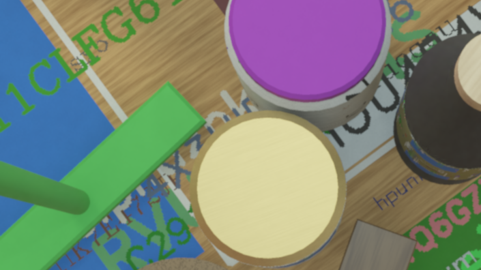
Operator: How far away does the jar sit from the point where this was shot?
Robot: 26 inches
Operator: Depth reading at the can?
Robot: 27 inches
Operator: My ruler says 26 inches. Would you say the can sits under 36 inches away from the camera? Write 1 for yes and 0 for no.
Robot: 1
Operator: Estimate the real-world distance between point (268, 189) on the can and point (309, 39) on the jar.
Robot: 3 inches
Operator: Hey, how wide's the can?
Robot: 3 inches
